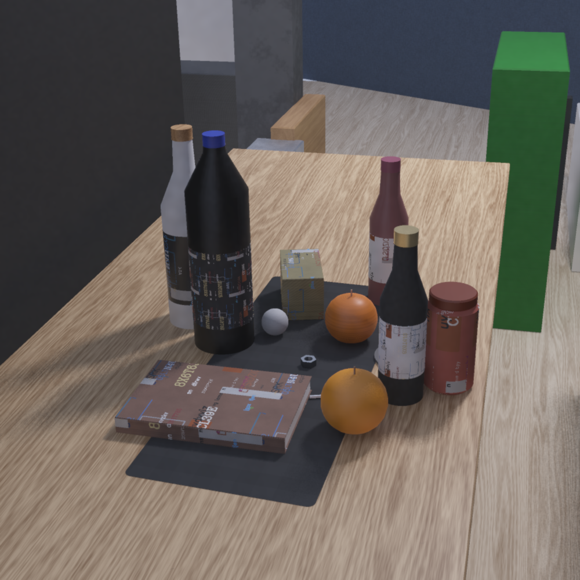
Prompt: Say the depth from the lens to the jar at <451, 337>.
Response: Approximately 1.153 meters

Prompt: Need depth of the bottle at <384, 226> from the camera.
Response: Approximately 1.382 meters

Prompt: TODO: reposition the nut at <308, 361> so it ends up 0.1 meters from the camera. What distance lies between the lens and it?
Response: Approximately 1.262 meters

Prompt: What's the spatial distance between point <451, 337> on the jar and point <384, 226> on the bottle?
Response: Approximately 0.284 meters

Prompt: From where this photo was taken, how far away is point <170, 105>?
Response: Approximately 2.174 meters

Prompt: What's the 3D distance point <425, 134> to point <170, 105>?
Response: Approximately 2.603 meters

